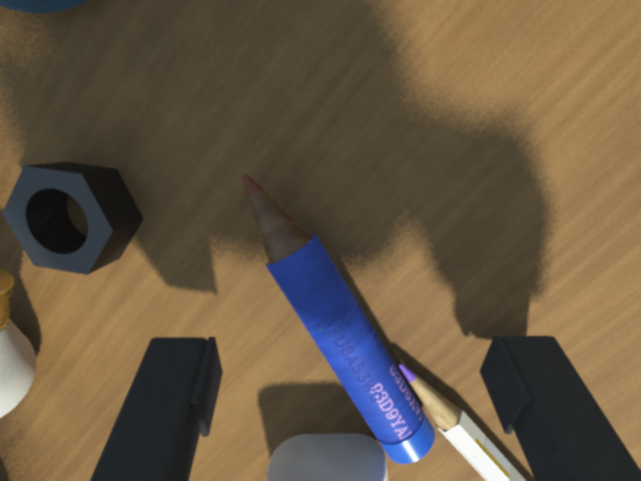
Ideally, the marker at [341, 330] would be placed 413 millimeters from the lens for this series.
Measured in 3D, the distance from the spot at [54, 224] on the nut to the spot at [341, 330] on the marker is 82 millimeters.
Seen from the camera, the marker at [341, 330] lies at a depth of 92 millimeters.
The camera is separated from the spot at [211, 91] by 95 millimeters.
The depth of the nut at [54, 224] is 104 millimeters.
